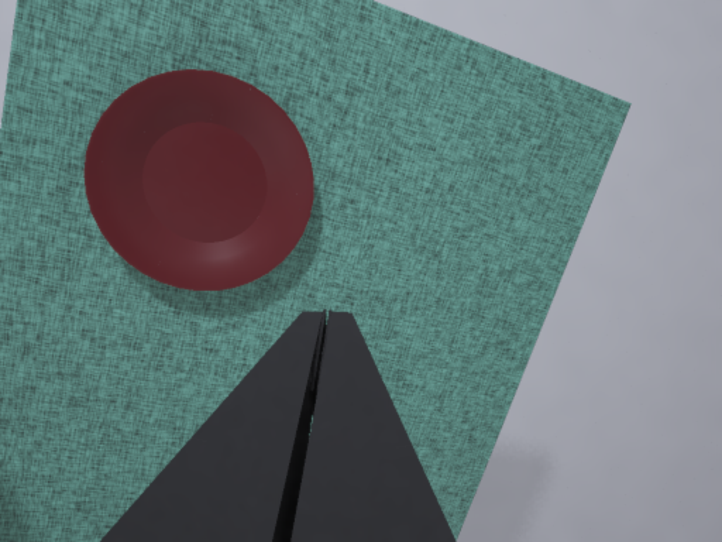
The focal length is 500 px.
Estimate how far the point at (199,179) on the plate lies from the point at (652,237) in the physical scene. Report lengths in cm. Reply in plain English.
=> roughly 152 cm
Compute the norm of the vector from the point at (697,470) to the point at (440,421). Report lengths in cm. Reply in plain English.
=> 186.8 cm
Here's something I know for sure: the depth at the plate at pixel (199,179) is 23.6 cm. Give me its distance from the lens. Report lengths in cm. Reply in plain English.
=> 23.6 cm, as you mentioned.
